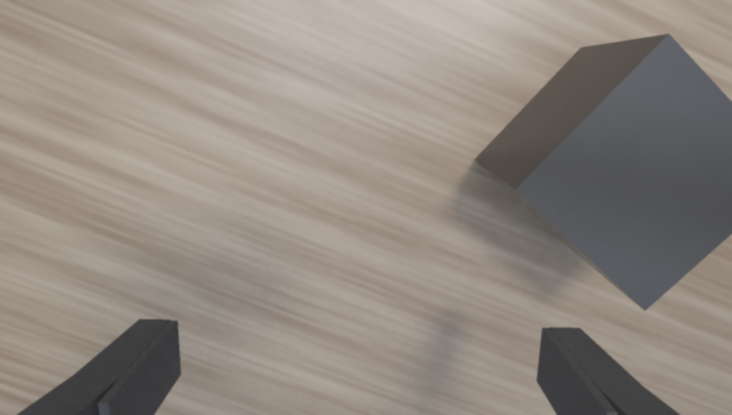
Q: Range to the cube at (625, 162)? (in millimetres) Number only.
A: 147
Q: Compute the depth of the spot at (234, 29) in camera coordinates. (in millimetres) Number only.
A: 194
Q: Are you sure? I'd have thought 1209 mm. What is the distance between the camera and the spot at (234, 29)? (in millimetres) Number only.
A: 194
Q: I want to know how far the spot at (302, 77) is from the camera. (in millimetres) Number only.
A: 199
